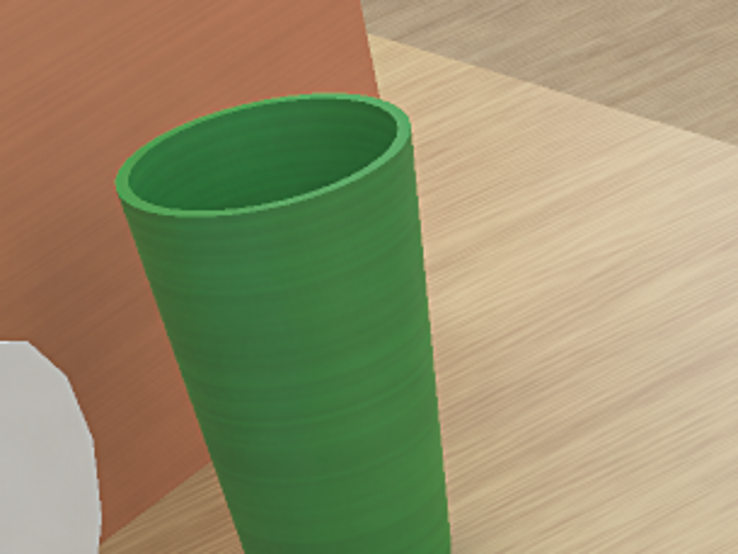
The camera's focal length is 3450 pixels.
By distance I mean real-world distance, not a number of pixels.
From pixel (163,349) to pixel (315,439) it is 100mm.
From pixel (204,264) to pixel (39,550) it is 104mm.
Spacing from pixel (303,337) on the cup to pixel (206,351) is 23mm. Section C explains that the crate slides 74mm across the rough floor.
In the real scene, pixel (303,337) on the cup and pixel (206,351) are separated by 23mm, point to point.
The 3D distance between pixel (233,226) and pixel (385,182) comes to 35mm.
